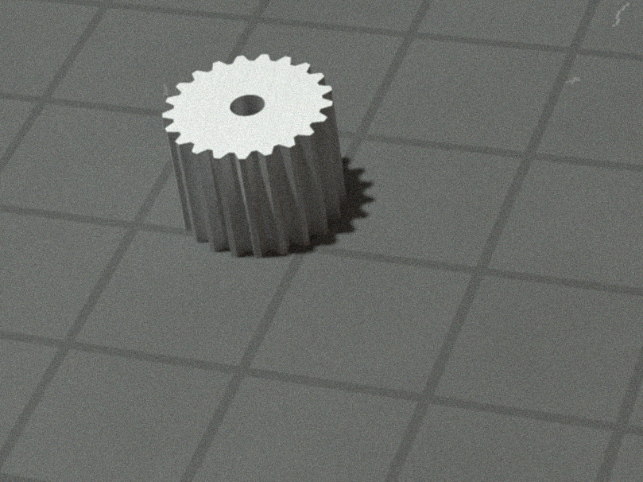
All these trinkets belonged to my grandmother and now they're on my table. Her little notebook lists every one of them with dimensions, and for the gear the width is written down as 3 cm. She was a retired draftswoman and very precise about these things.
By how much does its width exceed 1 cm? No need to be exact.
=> 2 cm
